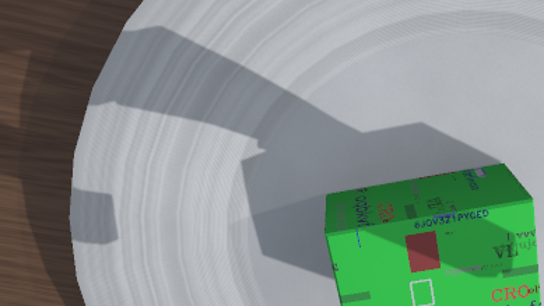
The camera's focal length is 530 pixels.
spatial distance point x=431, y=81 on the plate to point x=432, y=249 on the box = 6 cm
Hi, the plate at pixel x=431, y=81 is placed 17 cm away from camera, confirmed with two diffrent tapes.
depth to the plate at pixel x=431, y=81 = 17 cm
